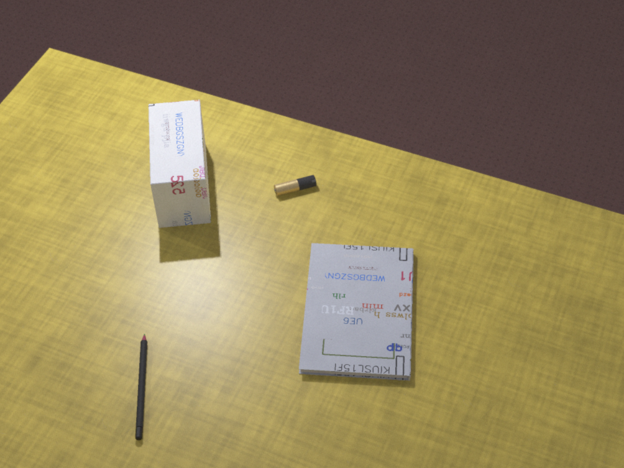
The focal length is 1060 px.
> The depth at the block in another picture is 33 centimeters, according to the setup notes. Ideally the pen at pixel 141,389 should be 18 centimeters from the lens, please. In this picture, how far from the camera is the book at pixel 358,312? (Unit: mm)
1153 millimeters
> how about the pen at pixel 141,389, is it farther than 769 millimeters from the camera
yes
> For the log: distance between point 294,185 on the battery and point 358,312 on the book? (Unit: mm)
198 millimeters
